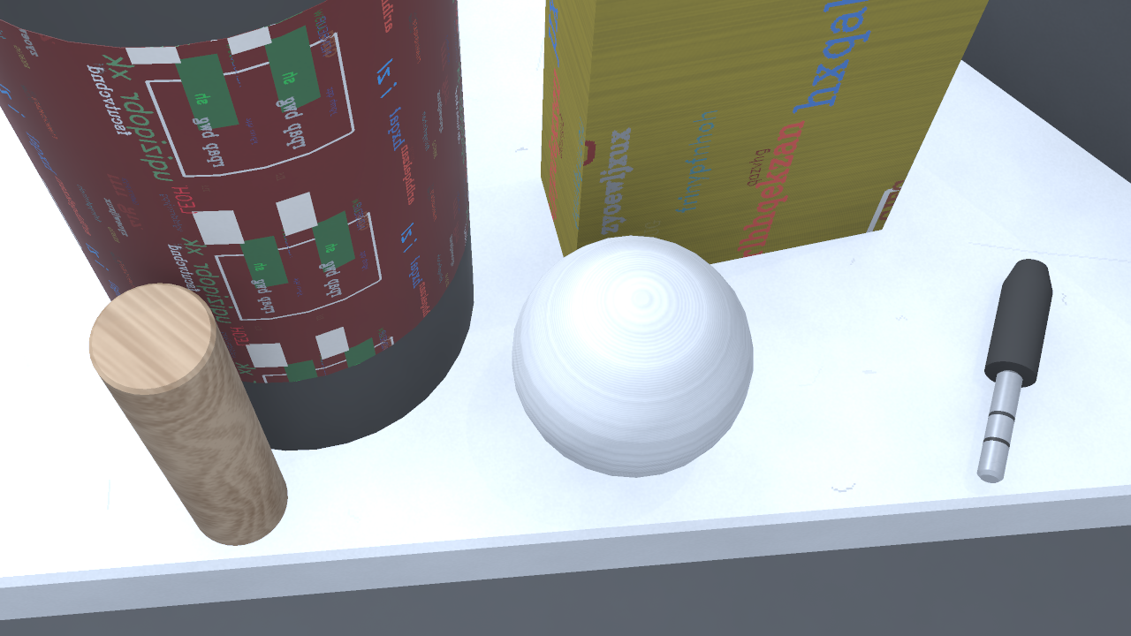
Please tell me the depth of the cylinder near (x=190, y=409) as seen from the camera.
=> The camera is 249 millimetres from the cylinder near (x=190, y=409).
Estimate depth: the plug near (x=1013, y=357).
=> Somewhere near 333 millimetres.
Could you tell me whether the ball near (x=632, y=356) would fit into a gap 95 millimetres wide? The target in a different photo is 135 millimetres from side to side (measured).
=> yes
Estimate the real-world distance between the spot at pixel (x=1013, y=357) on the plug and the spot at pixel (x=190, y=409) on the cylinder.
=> I get 202 millimetres.
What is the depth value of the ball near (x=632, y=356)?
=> Maybe 284 millimetres.
